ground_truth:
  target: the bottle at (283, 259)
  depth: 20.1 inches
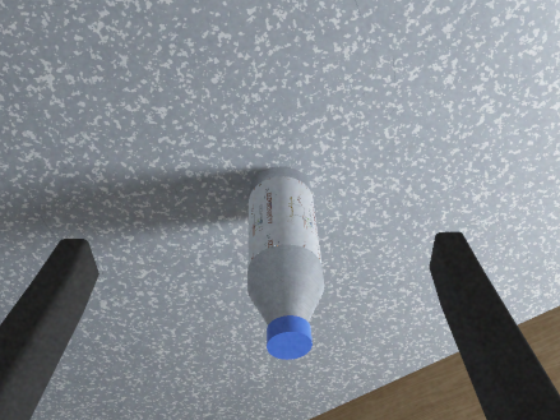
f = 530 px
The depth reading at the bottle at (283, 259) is 20.1 inches.
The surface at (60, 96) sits 22.2 inches from the camera.
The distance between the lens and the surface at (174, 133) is 23.5 inches.
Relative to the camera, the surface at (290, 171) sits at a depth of 24.6 inches.
